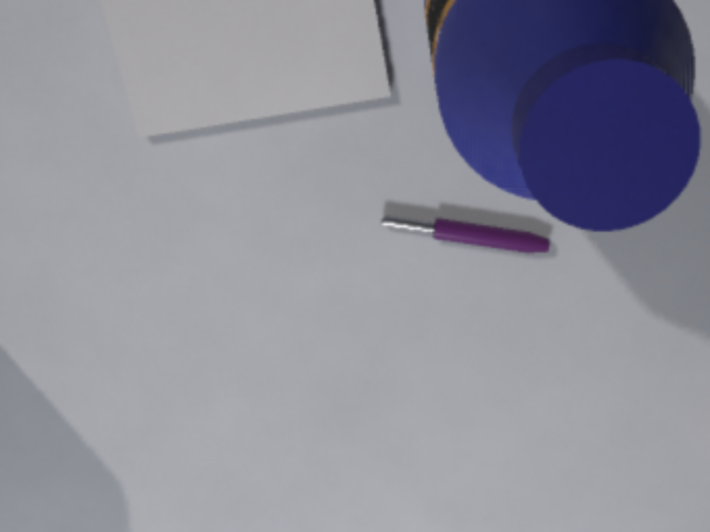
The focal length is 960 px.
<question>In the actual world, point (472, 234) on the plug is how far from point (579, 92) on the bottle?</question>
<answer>About 16.6cm, straight-line.</answer>
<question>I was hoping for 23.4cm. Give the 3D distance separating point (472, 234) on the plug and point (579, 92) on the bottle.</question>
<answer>Estimated: 16.6cm.</answer>
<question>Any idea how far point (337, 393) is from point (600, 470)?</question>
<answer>It comes to 10.4cm.</answer>
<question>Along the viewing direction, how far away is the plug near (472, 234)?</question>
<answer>Roughly 31.8cm from the viewpoint.</answer>
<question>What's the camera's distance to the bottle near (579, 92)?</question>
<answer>The camera is 15.3cm from the bottle near (579, 92).</answer>
